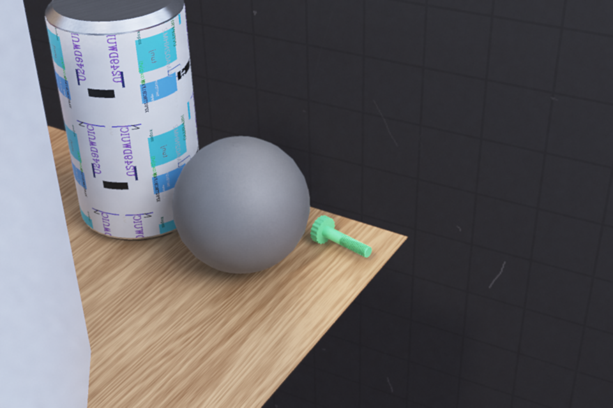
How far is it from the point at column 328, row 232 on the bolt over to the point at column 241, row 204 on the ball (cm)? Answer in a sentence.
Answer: They're about 7 cm apart.
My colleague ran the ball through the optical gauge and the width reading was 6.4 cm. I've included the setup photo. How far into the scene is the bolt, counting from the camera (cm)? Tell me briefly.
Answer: Depth: 48.3 cm.
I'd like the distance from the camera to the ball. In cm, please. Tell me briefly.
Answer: 42.9 cm from the camera.
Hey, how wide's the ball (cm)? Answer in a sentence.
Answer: You said it's 6.4 cm.
